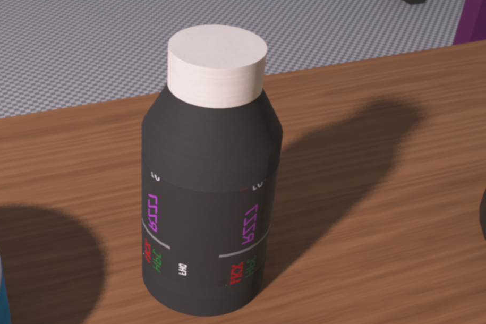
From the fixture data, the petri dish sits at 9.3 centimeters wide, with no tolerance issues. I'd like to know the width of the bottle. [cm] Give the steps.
Distance ~ 23.3 cm
Edges: (141, 170), (278, 170)
Apparent size = 278 - 141 = 137 px
Focal length ~ 710 px
Physical size = distance * apparent size / focal length = 23.3 * 137 / 710 = 4.5 cm
